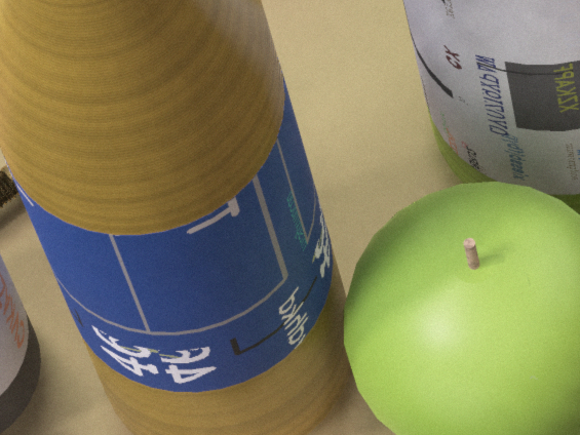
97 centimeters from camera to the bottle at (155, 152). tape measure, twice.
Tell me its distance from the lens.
97 centimeters
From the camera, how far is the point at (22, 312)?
about 113 centimeters
